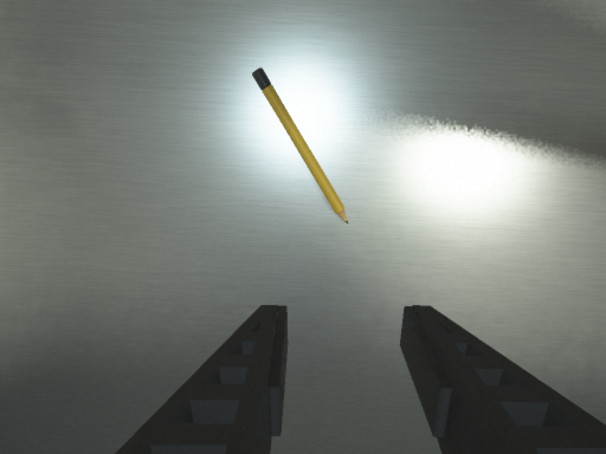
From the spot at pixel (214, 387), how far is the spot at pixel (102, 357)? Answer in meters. 0.361 m
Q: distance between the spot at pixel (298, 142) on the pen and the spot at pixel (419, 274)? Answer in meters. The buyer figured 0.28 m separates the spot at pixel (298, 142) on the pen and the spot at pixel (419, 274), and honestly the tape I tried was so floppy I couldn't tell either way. 0.163 m
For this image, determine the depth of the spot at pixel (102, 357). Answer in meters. 0.355 m
